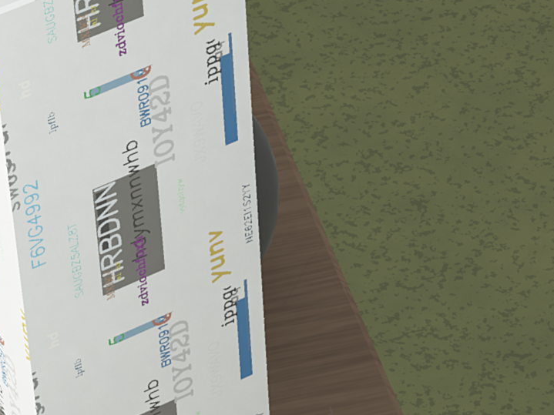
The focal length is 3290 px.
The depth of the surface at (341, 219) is 227 centimetres.
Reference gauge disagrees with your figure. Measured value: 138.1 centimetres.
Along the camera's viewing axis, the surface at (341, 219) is 138.1 centimetres out.
